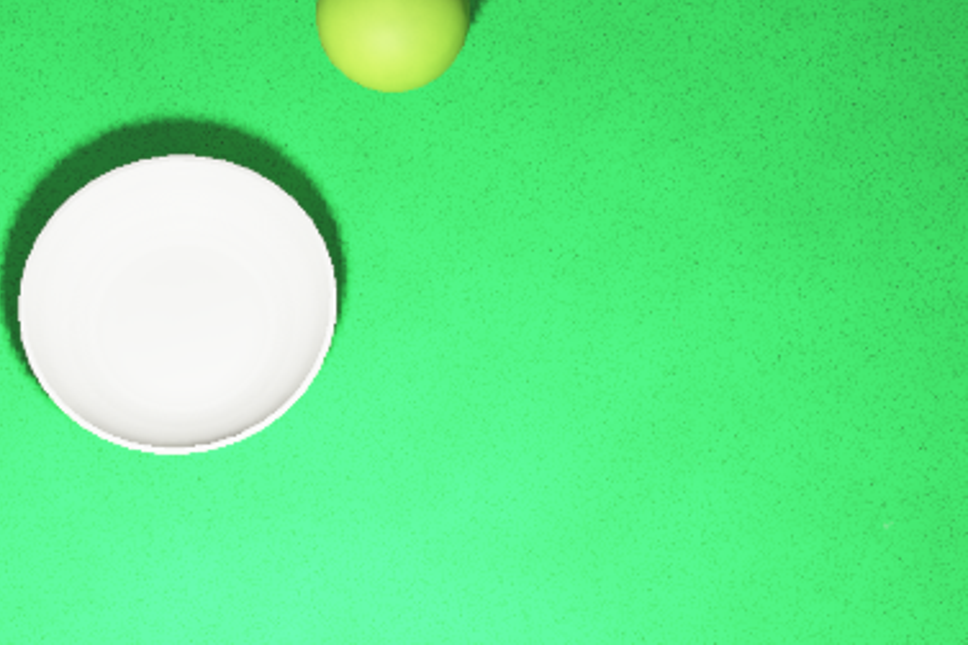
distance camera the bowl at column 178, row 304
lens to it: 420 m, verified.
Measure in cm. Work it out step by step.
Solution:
420 m can't be right, so I'll go by the picture.
Actual size ≈ 16.4 cm
Opposite edges: (19, 305), (335, 305)
Apparent size = 335 - 19 = 316 px
Focal length ≈ 7140 px
Depth = focal length × actual size / apparent size = 7140 × 16.4 / 316 = 370.6 cm
